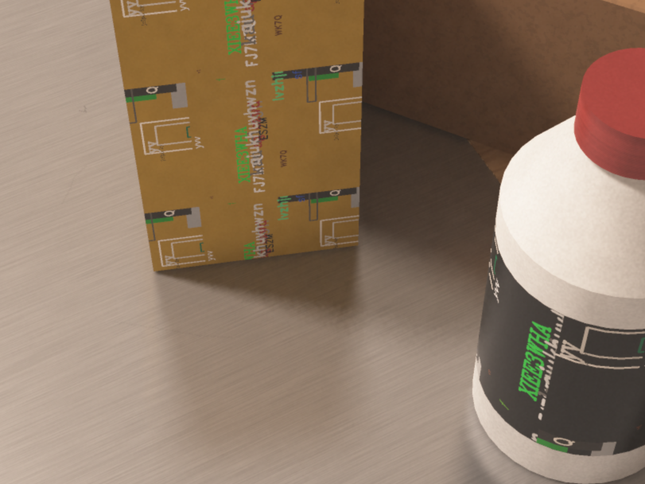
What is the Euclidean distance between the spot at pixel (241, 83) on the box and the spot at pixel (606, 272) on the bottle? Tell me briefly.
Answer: Around 11.9 cm, point to point.
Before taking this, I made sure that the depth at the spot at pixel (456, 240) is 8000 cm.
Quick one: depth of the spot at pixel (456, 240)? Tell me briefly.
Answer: Roughly 43.3 cm. The 8000 cm figure must have the wrong number or unit.
